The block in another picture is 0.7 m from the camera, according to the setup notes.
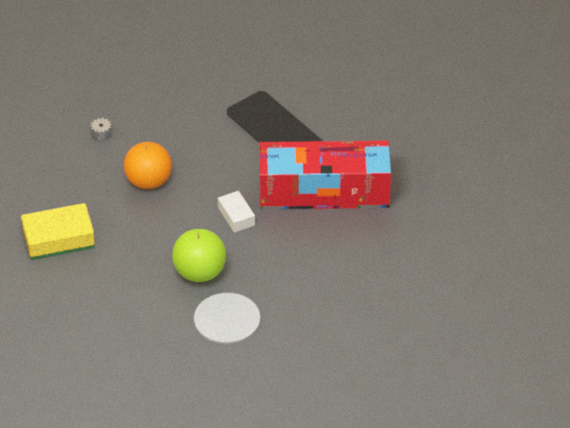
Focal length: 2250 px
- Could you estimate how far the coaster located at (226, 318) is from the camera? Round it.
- 3.3 m
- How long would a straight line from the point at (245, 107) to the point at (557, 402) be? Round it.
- 0.7 m
